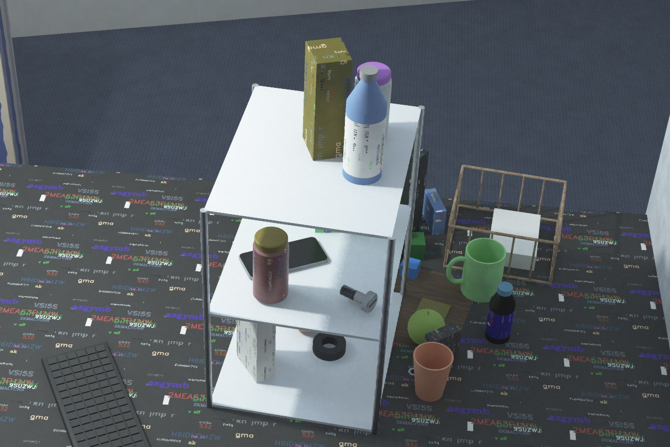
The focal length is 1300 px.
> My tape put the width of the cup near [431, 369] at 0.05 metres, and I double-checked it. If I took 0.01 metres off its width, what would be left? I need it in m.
0.04 metres
